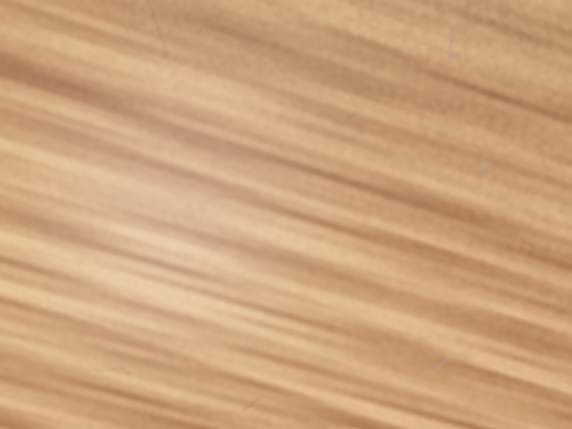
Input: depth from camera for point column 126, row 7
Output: 144 millimeters
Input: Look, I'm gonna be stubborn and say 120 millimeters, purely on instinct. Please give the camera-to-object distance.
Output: 144 millimeters
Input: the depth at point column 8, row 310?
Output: 147 millimeters
